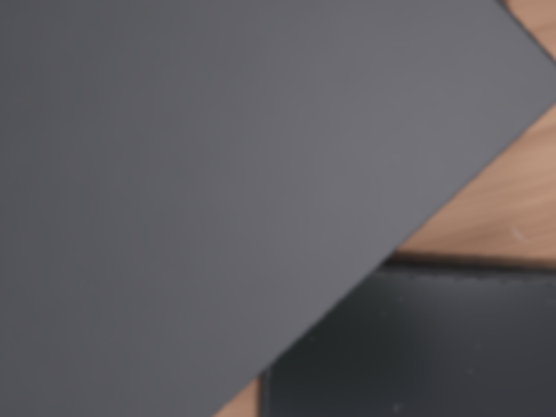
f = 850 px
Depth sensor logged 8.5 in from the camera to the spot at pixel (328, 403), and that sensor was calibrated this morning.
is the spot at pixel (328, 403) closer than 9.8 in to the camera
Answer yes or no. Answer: yes
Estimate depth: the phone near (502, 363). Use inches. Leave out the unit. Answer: 8.3
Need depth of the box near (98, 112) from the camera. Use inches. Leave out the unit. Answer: 5.6
